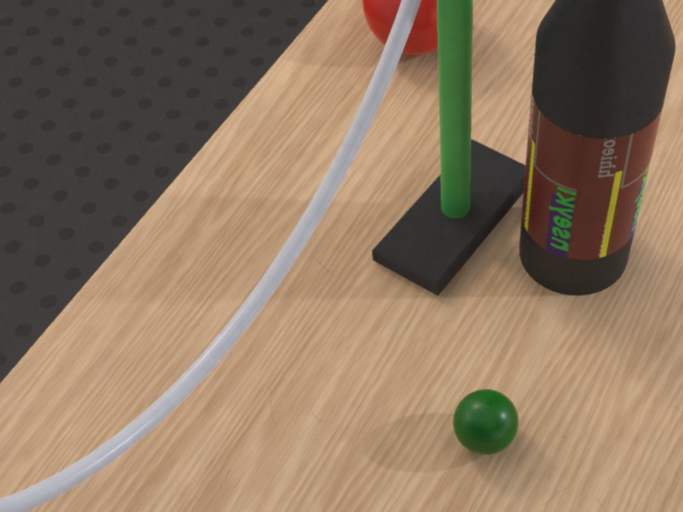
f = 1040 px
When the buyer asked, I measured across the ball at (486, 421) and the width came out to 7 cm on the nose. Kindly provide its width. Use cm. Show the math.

Real span = 7.0 cm (your figure)
Answer: 7.0 cm
